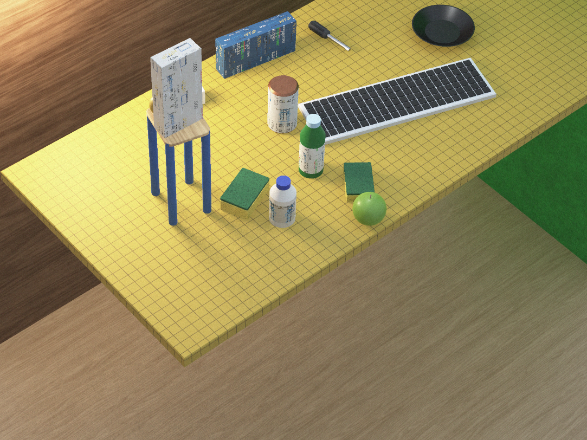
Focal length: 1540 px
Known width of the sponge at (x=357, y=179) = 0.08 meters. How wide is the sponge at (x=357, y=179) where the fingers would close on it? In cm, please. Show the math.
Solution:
Real size = 8.0 cm (from the question)
There's nothing to calculate: the width is 8.0 cm.
